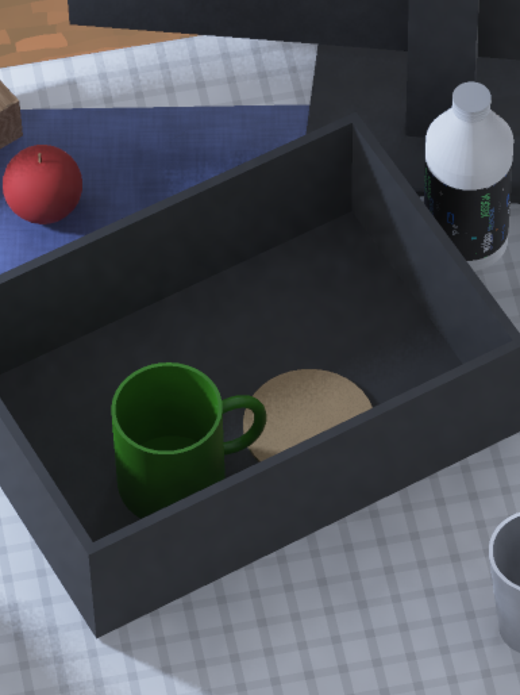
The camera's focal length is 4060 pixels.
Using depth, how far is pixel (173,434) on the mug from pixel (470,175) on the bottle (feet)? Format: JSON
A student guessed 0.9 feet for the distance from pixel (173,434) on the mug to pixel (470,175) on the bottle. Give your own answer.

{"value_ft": 1}

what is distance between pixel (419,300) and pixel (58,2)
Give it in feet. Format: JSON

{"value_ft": 4.7}

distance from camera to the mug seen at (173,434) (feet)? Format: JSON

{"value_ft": 10.5}

